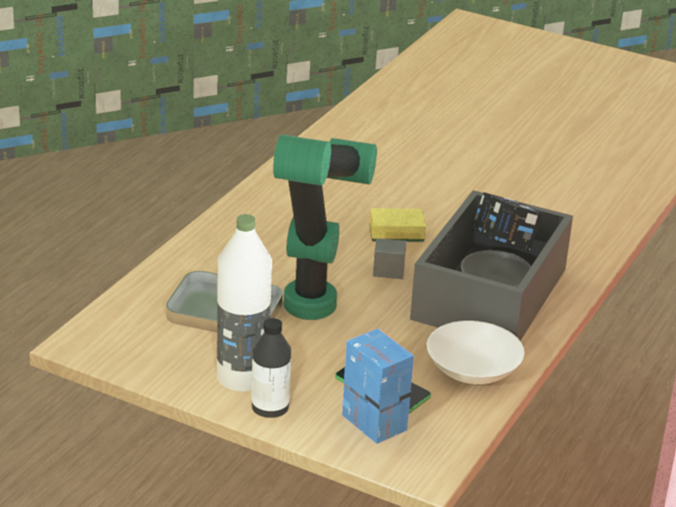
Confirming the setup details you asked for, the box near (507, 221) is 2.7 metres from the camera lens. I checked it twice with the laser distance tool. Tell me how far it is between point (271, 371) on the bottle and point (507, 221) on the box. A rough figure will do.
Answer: About 0.5 metres
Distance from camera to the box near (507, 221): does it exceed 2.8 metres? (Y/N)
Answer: N
